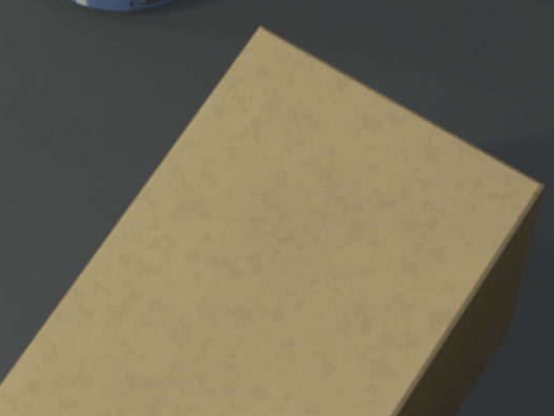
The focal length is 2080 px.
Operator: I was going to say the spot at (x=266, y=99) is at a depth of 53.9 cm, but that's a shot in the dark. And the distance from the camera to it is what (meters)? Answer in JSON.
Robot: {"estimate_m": 0.389}
